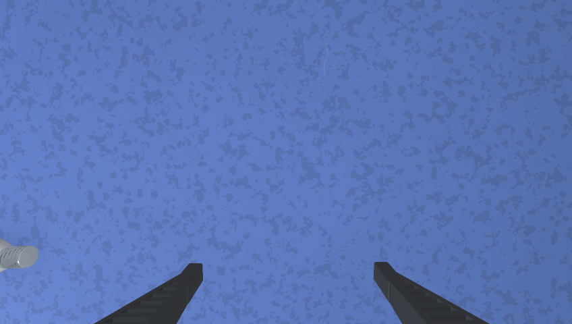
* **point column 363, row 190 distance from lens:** 18.2 centimetres
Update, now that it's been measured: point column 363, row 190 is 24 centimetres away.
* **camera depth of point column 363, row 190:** 24 centimetres
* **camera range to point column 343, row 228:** 24.2 centimetres
